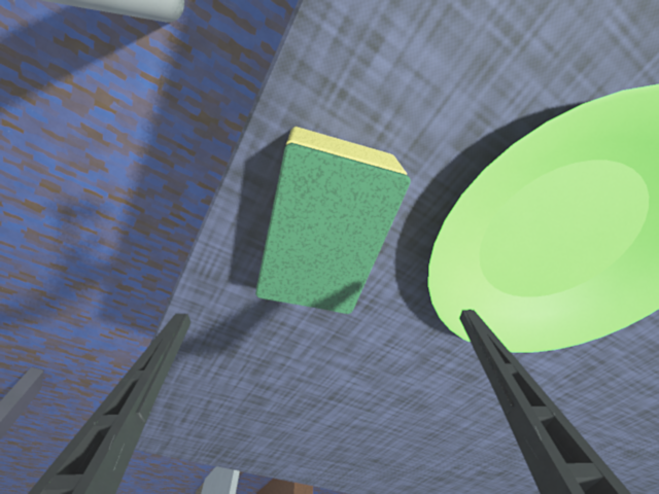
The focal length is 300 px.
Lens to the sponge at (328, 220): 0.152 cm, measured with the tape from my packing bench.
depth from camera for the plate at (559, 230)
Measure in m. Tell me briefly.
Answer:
Around 0.199 m.
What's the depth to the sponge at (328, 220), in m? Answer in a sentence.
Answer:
0.152 cm can't be right. It looks like about 0.152 m.
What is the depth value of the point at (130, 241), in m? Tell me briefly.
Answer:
Roughly 0.985 m.
